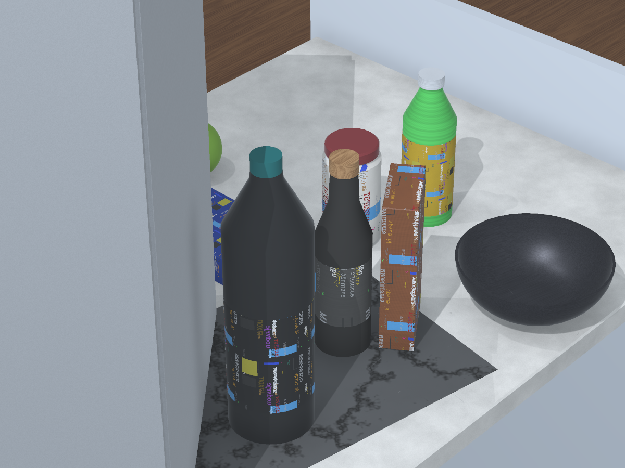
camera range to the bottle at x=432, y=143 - 194 centimeters
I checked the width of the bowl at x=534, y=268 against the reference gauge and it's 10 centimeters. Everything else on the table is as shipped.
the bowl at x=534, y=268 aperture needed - 10 centimeters
